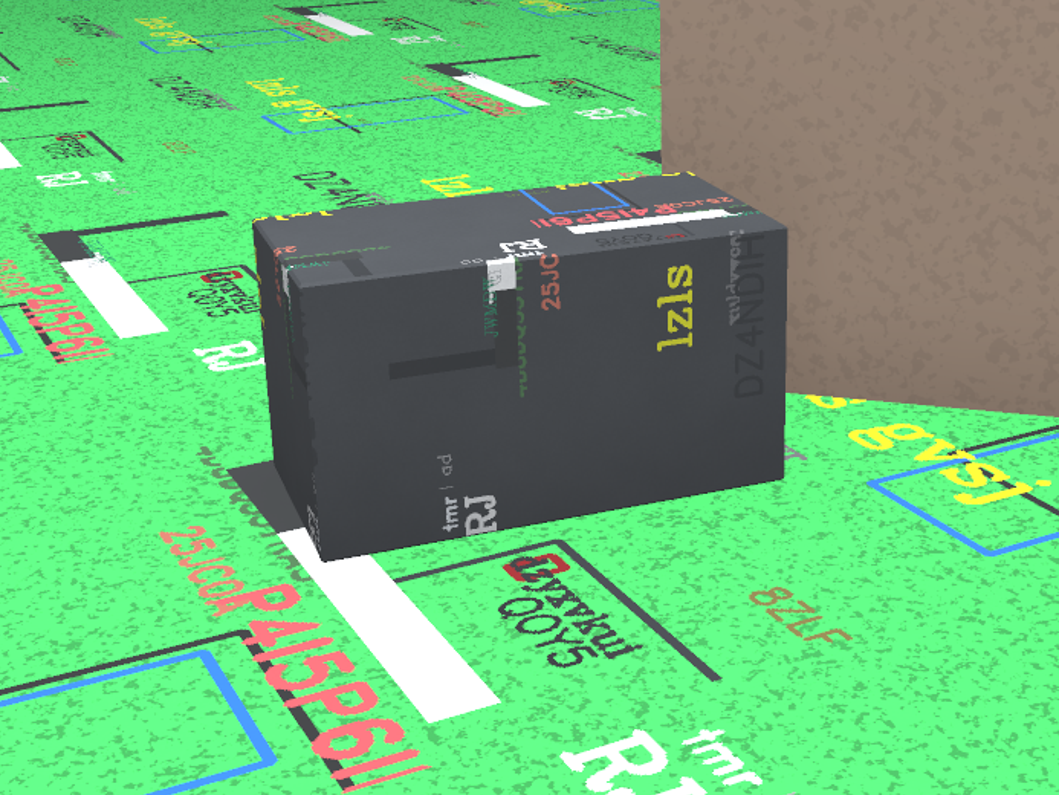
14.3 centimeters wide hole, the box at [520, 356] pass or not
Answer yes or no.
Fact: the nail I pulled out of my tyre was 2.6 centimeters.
Yes.
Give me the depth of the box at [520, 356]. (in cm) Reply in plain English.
The range from the camera to the box at [520, 356] is 42.6 centimeters.
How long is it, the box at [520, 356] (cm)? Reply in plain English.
The span of the box at [520, 356] along its longest direction is 13.7 centimeters.
